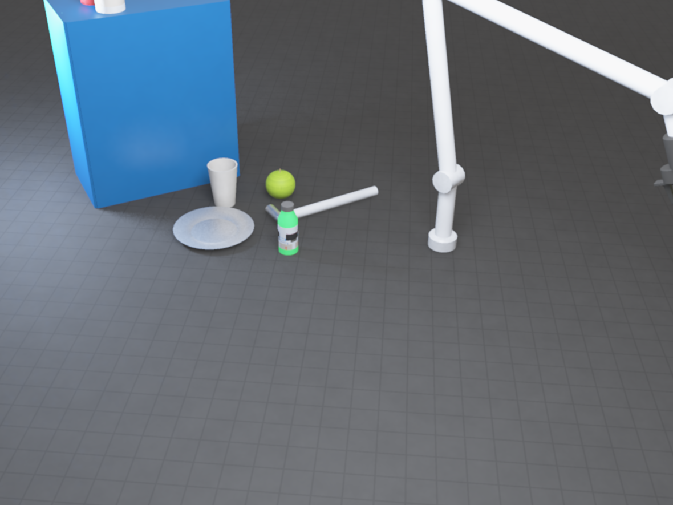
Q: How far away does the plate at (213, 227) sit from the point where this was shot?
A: 206 cm
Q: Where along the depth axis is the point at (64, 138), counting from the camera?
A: 248 cm
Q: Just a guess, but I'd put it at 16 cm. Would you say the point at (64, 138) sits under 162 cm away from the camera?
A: No
